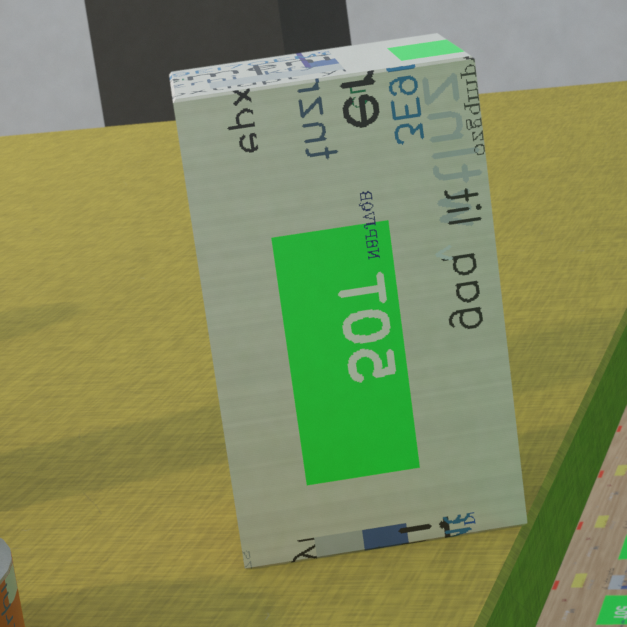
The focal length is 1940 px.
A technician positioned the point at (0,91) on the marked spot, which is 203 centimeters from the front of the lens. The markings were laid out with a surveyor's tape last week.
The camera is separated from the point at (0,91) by 203 centimeters.
